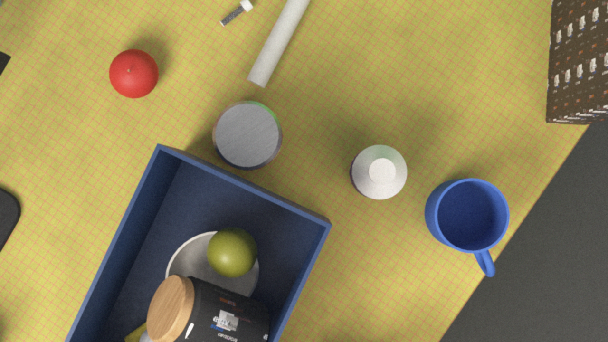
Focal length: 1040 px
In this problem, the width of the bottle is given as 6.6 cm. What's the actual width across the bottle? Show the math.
Real span = 6.6 cm (given)
There's nothing to calculate: the width is 6.6 cm.
